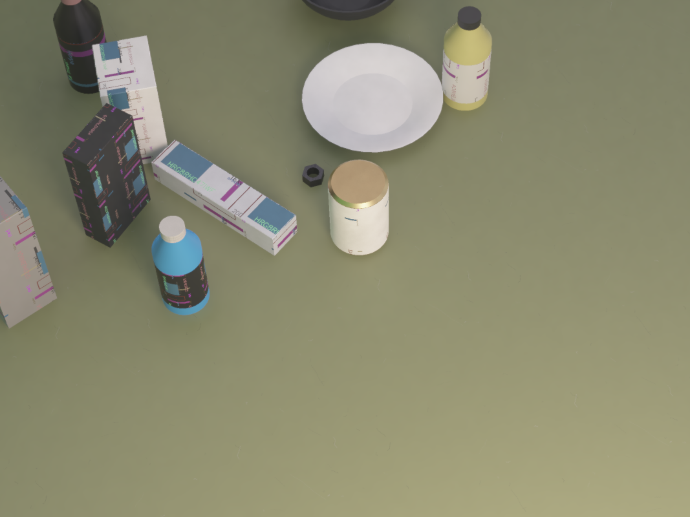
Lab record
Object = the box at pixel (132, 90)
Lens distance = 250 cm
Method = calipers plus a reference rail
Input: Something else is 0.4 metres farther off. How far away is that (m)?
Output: 2.9 metres
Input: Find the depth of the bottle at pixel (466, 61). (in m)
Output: 2.6 metres
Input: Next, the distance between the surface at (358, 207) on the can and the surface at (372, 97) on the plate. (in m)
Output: 0.36 metres
